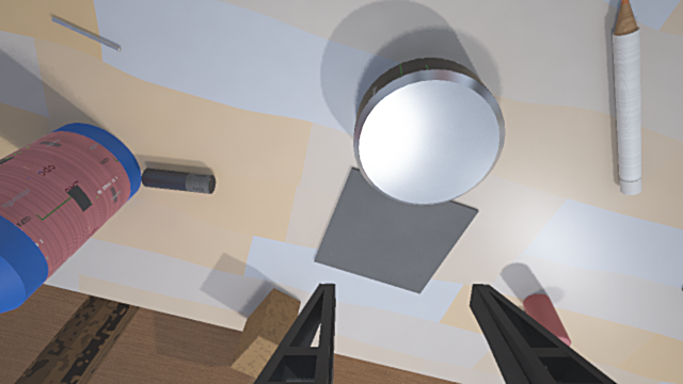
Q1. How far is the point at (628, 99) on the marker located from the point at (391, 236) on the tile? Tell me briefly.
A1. Looks like 0.171 metres.

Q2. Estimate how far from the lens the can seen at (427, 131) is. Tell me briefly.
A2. About 0.195 metres from the camera.

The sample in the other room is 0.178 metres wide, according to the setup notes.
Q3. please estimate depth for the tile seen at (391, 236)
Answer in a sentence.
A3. Its depth is about 0.281 metres.

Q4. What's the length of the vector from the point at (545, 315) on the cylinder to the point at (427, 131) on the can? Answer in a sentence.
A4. It's about 0.199 metres.

